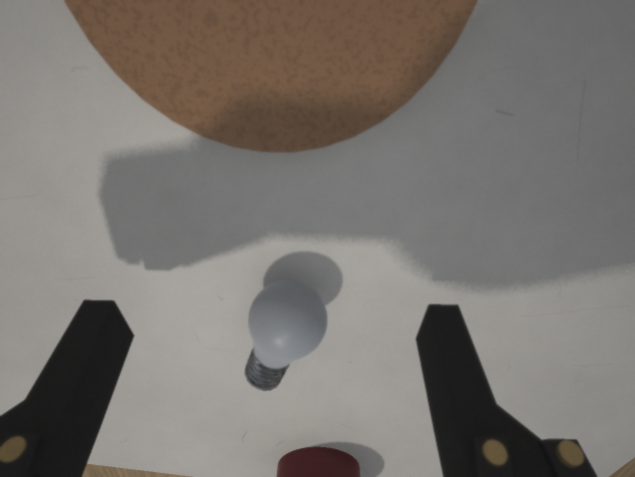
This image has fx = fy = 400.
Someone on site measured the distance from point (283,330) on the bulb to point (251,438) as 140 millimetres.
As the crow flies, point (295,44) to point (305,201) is 56 millimetres.
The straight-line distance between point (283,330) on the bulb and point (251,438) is 140 millimetres.
